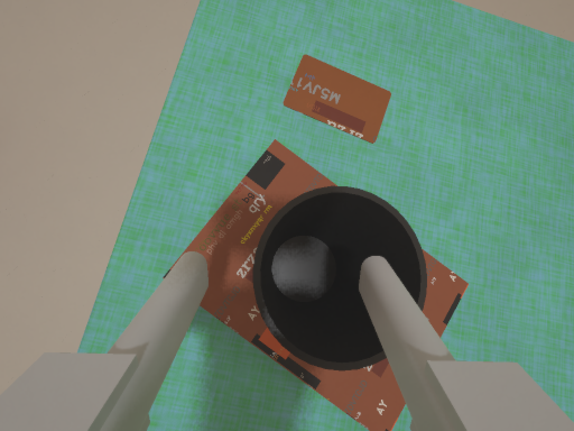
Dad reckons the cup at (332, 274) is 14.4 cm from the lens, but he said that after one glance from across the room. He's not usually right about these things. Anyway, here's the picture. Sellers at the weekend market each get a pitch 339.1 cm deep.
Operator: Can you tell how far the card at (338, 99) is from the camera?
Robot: Close to 23.8 cm.
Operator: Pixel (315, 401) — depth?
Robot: Close to 19.6 cm.
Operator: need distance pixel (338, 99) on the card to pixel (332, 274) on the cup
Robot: Roughly 14.9 cm in a straight line.
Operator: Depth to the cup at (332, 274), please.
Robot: About 20 cm.
